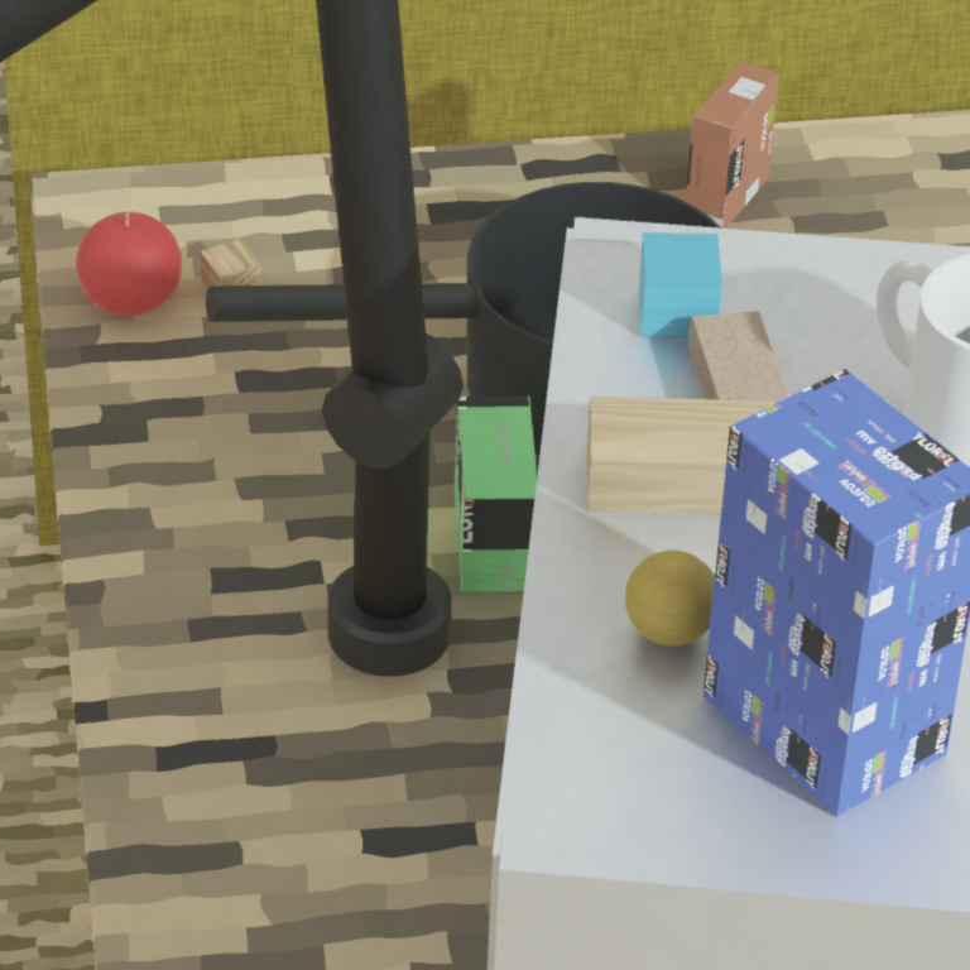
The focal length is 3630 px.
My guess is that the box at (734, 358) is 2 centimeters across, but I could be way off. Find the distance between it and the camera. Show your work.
Physical size ≈ 3.8 cm
Opposite edges: (695, 371), (770, 347)
Size in pixels = √((770 − 695)² + (371 − 347)²) = 79 px
Distance = focal length × physical size ÷ size in pixels = 3630 × 3.8 ÷ 79 = 174.6 cm
